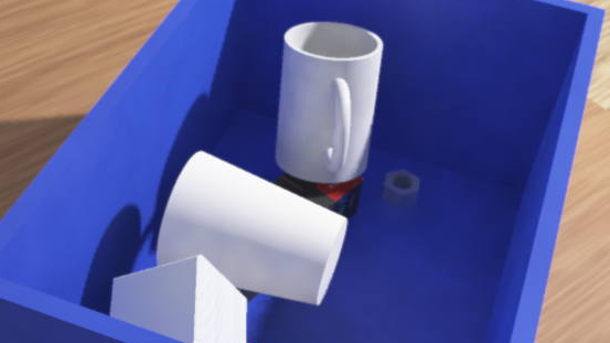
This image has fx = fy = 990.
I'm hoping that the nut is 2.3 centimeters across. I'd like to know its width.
2.7 centimeters
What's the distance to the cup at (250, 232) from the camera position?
58.5 centimeters
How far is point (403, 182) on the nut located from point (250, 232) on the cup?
21.9 centimeters
